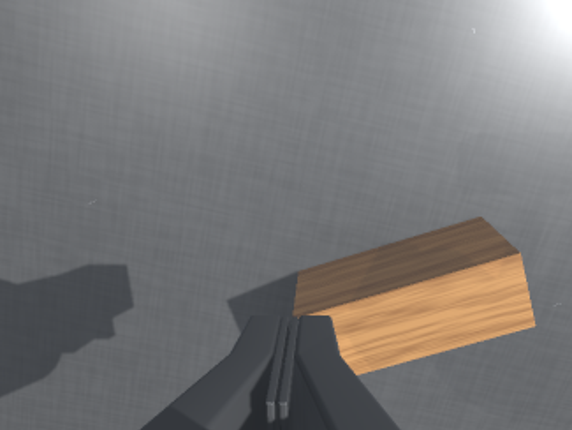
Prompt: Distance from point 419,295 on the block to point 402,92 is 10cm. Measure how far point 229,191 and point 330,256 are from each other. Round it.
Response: 6cm

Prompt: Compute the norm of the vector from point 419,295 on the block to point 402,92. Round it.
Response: 10cm

